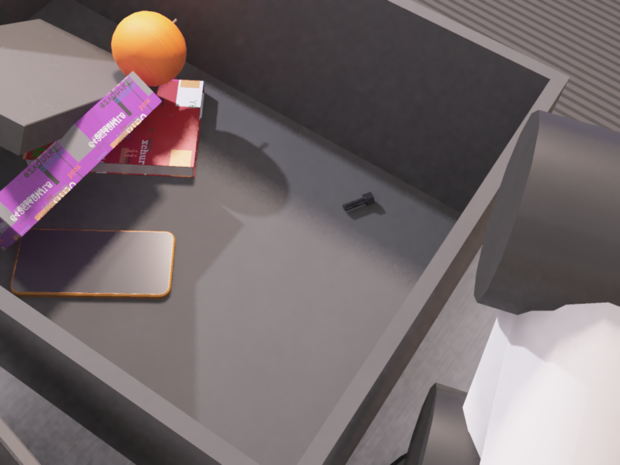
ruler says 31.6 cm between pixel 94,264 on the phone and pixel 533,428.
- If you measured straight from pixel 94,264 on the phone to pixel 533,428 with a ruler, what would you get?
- 31.6 cm.
